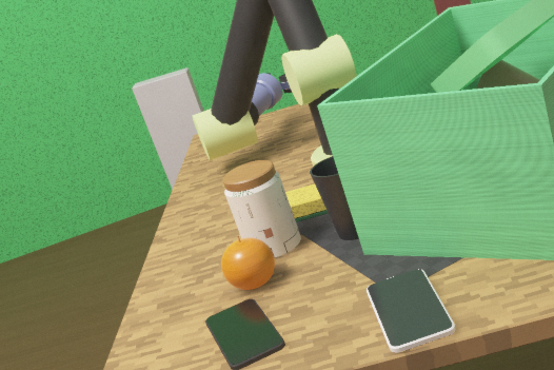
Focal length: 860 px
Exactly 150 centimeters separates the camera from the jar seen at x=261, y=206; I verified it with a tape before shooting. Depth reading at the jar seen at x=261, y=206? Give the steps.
Distance = 150.0 cm (your figure)
Answer: 150.0 cm
